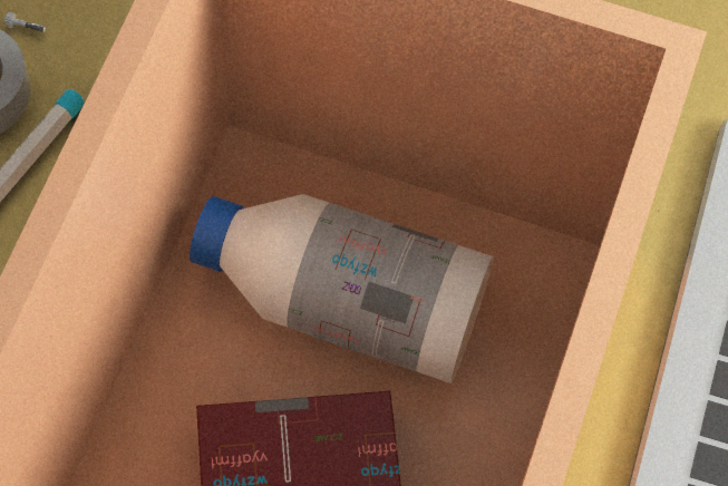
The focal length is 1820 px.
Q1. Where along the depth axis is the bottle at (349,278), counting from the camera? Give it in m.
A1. 0.743

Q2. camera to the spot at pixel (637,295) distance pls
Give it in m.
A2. 0.806

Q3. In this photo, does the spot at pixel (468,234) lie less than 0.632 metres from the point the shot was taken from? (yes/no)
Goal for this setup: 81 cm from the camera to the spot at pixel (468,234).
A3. No.

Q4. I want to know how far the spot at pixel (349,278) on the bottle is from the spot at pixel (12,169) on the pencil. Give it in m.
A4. 0.173

